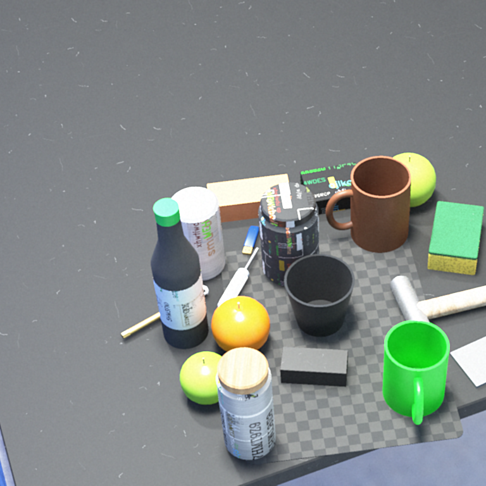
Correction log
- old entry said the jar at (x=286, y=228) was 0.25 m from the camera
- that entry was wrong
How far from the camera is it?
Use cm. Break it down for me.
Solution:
Actual span ≈ 7.6 cm
Edge pixels: (260, 235), (318, 232)
Span in pixels = sqrt((318 - 260)^2 + (235 - 232)^2) = 58 px
Focal length ≈ 1130 px
Distance from the camera = focal length * actual span / span in pixels = 1130 * 7.6 / 58 = 148.1 cm
